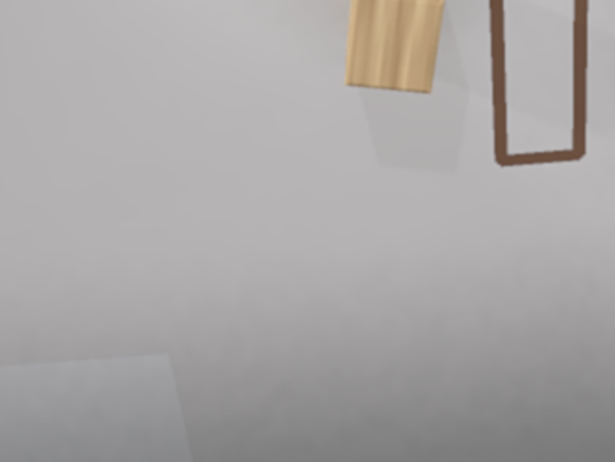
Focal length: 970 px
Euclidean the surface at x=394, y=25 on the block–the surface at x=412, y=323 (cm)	10
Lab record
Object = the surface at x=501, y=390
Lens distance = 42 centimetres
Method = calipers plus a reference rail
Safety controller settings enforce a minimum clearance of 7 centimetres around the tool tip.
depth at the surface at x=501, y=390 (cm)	42
